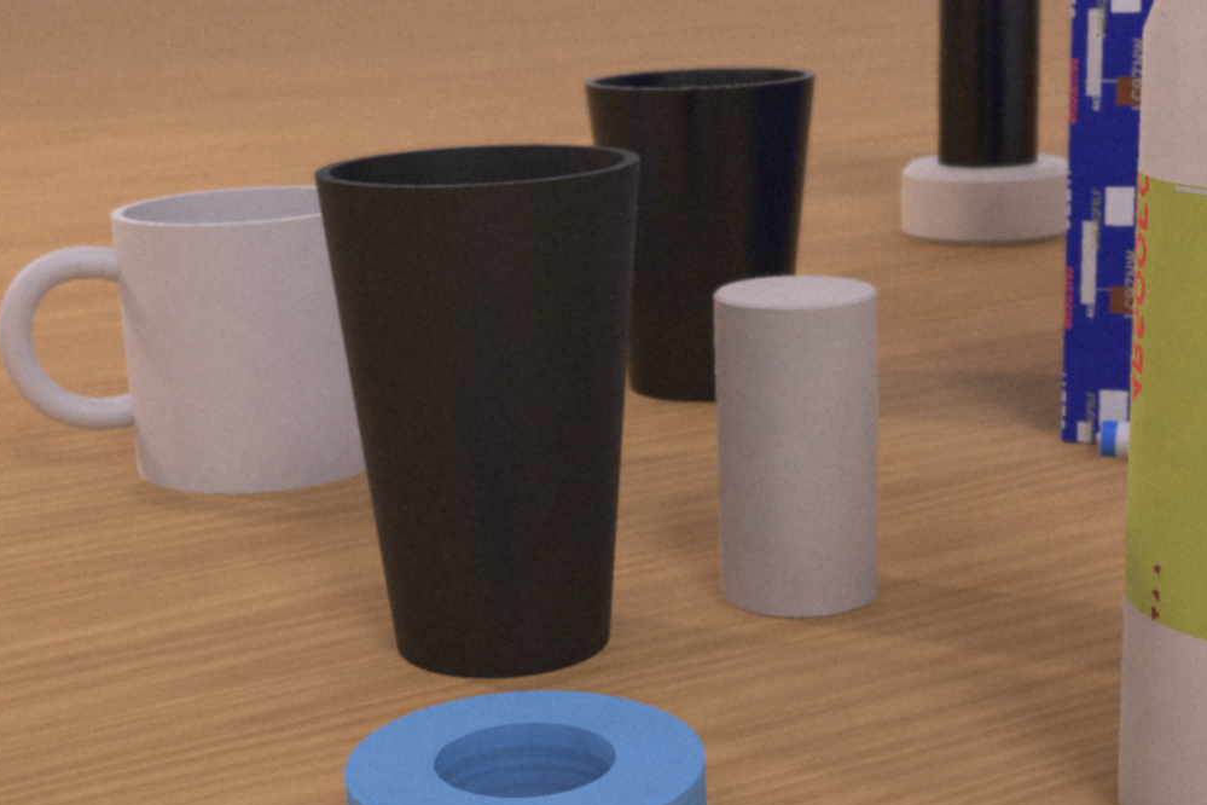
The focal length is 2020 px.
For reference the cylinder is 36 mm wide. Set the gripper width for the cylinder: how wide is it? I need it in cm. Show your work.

Physical span ≈ 3.6 cm (from the question)
Answer: 3.6 cm
